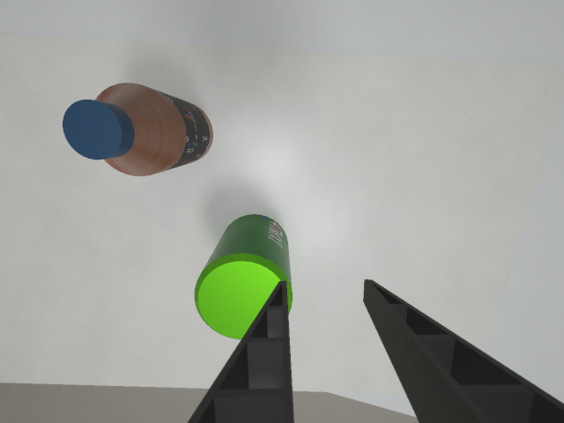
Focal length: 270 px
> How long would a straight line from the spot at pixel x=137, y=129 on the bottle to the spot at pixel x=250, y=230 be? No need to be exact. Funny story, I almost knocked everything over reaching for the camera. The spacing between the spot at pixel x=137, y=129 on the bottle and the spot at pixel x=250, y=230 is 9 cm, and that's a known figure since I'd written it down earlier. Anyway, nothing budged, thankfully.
9 cm
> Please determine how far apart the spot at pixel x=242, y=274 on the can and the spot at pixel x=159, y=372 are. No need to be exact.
20 cm
